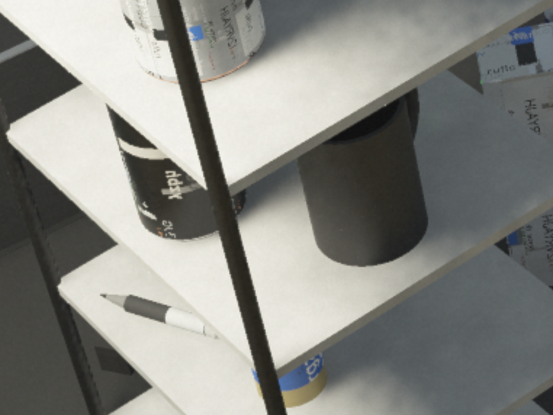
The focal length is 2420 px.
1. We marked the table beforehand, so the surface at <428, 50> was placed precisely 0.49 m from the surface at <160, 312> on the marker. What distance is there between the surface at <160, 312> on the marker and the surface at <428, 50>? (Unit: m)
0.49 m
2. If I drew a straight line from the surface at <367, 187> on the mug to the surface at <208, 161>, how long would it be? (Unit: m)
0.21 m
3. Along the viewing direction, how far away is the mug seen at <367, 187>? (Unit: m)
1.88 m
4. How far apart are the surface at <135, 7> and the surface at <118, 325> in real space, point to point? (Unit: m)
0.49 m
